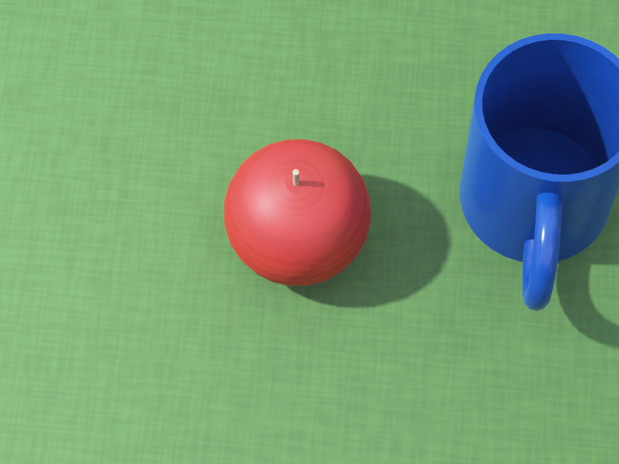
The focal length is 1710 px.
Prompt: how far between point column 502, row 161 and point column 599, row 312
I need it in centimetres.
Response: ~9.7cm

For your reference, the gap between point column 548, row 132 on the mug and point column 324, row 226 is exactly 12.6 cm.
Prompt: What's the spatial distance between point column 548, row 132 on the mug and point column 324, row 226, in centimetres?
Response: 12.6cm

